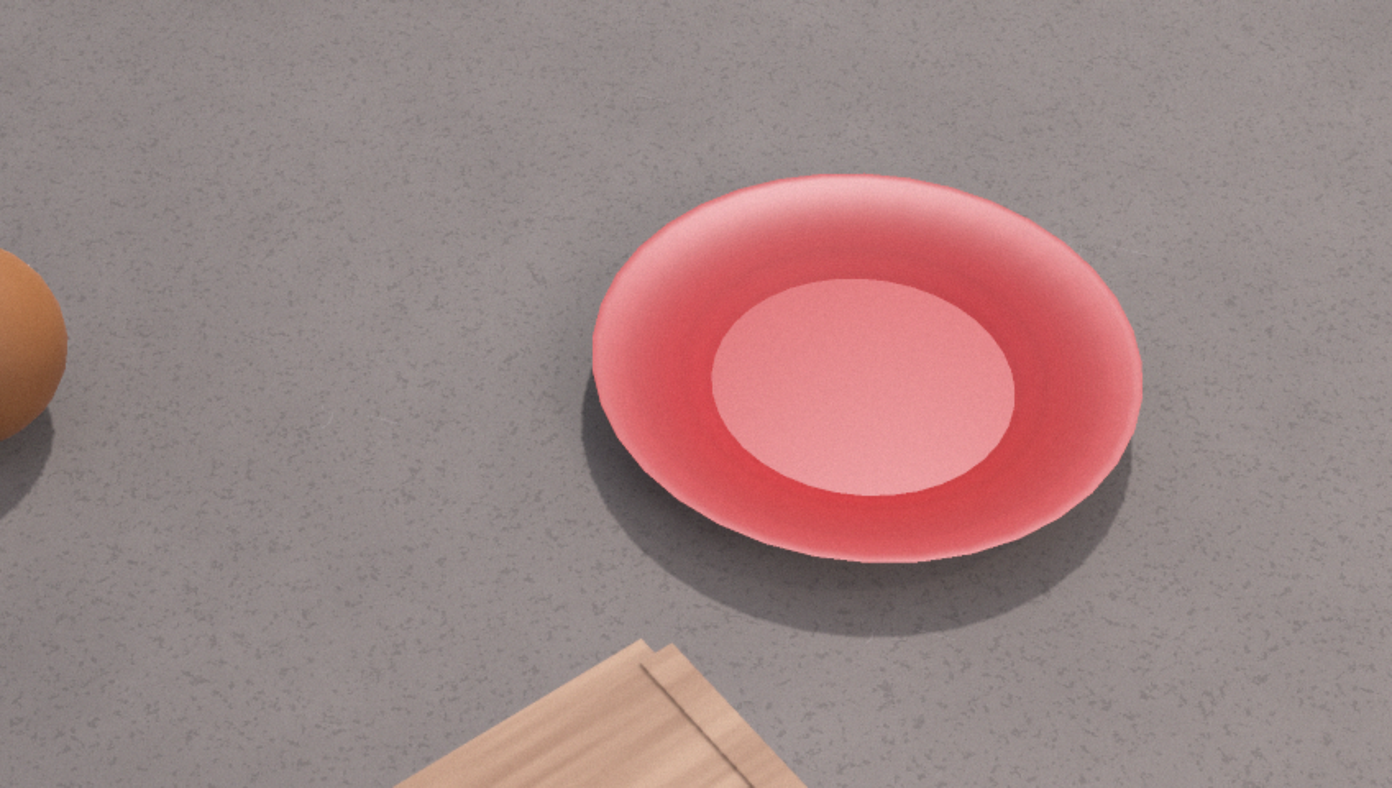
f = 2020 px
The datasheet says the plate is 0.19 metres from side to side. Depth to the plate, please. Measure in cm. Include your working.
Physical size = 19.0 cm (as stated)
Endpoints: (593, 368), (1141, 368)
Size in the image = 1141 - 593 = 548 px
Distance from the camera = focal length * physical size / size in the image = 2020 * 19.0 / 548 = 70.0 cm
